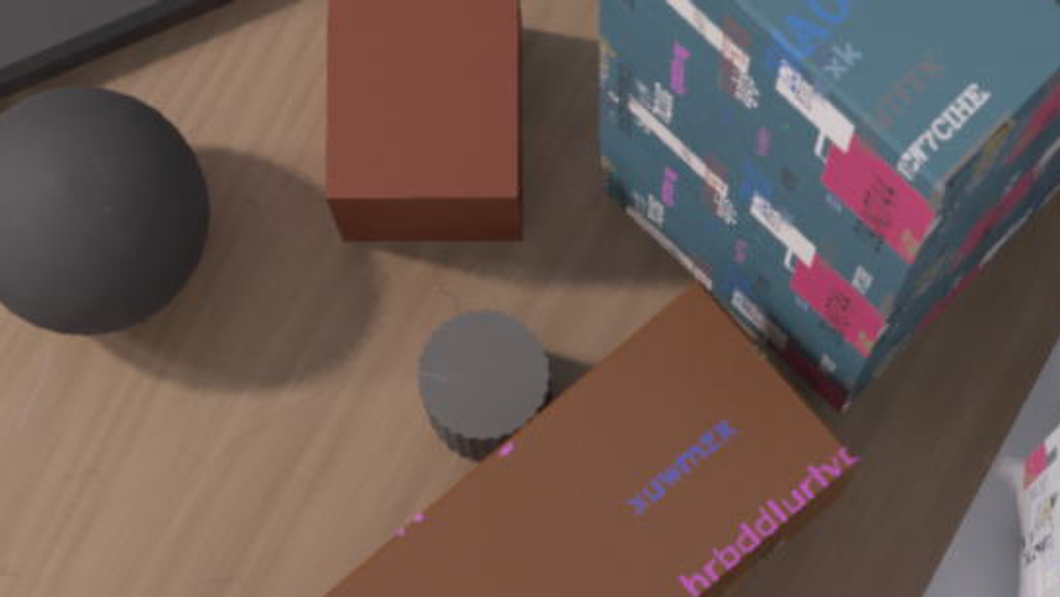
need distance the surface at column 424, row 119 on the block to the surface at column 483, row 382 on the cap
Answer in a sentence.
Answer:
From the surface at column 424, row 119 on the block to the surface at column 483, row 382 on the cap it is 45 millimetres.
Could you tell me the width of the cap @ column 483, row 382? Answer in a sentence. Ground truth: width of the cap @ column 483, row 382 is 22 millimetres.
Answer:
Width-wise, the cap @ column 483, row 382 comes in at 22 millimetres.
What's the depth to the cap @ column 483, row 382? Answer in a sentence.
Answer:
The z-distance from the camera to the cap @ column 483, row 382 is 489 millimetres.
